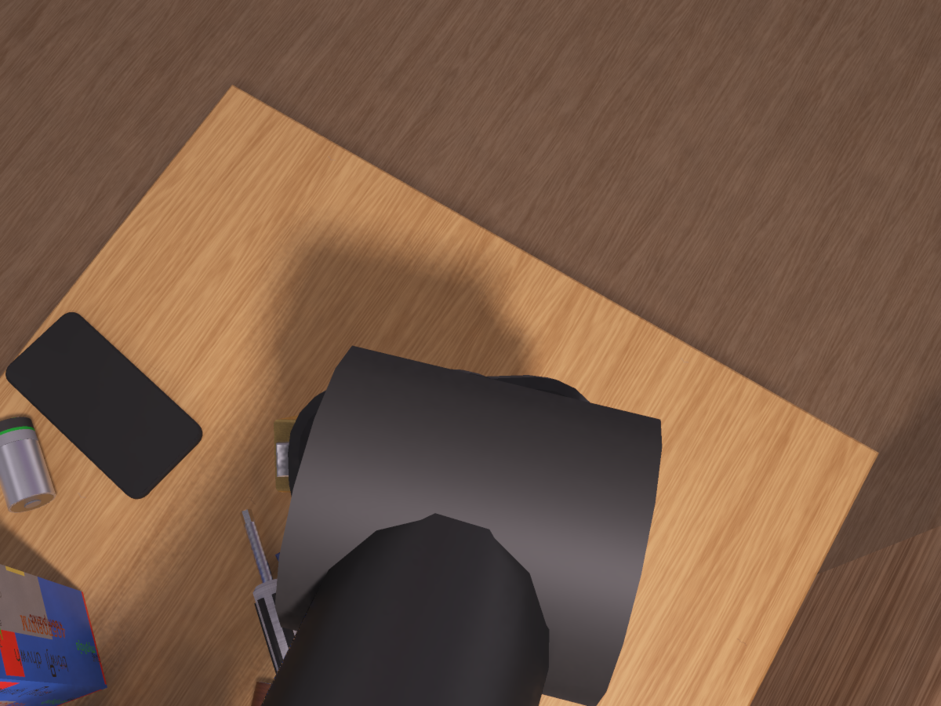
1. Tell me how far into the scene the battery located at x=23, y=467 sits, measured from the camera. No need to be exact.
77 cm
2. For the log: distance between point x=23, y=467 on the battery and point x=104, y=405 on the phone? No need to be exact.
7 cm
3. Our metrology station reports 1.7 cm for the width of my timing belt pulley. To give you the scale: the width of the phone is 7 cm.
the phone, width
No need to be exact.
7 cm
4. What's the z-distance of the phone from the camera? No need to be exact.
81 cm
